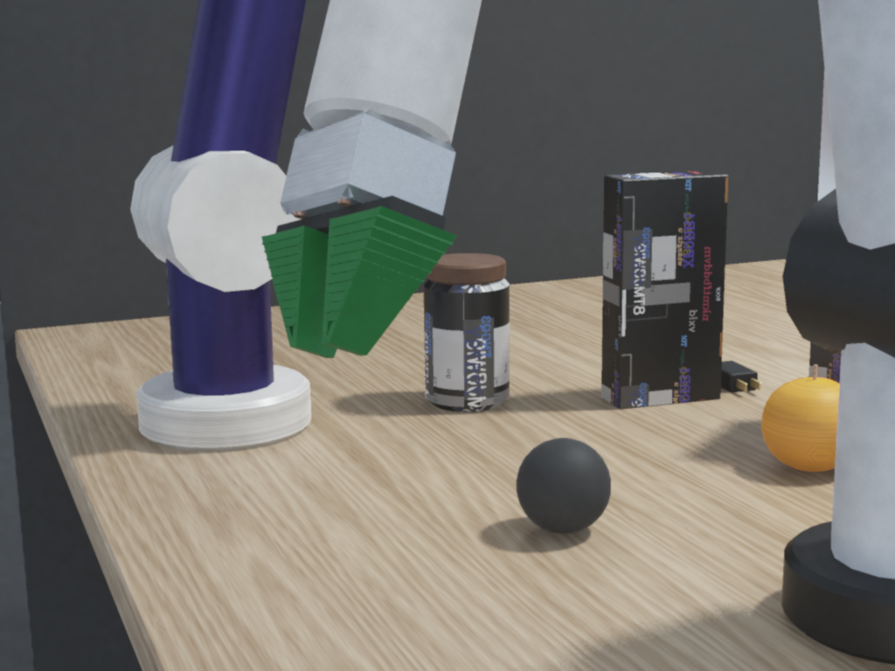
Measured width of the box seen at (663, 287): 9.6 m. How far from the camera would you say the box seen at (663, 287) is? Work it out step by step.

9.6 m can't be right, so I'll go by the picture.
Physical size ≈ 9.6 cm
Endpoints: (603, 289), (724, 290)
Size in the image = sqrt((724 - 603)^2 + (290 - 289)^2) = 121 px
Focal length ≈ 1330 px
Depth = focal length * physical size / size in the image = 1330 * 9.6 / 121 = 105.5 cm
